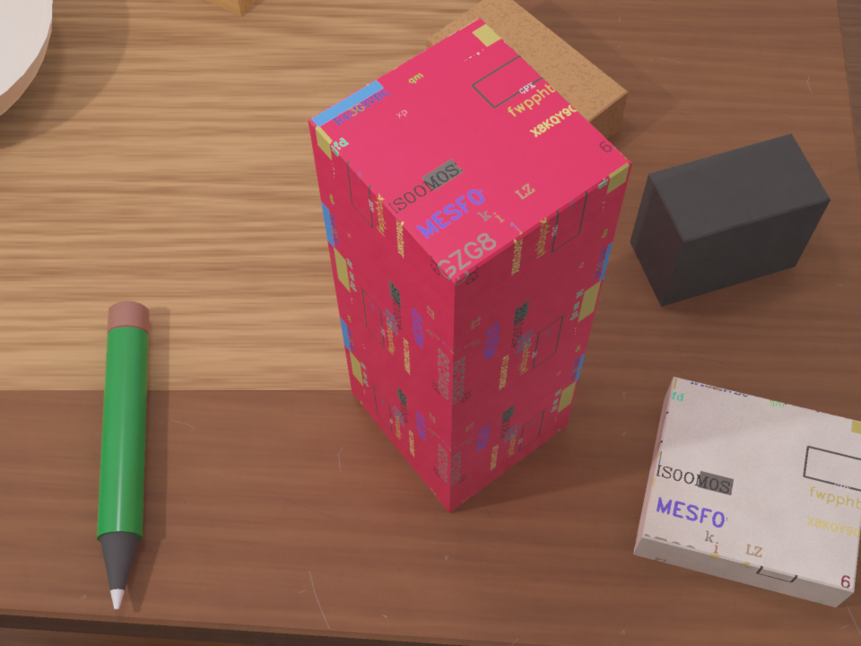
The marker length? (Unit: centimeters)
approximately 14 centimetres

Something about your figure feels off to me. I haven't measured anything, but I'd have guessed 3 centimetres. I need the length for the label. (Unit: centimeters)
approximately 14 centimetres

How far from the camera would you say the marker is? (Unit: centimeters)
approximately 49 centimetres

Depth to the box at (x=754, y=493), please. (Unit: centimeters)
approximately 47 centimetres

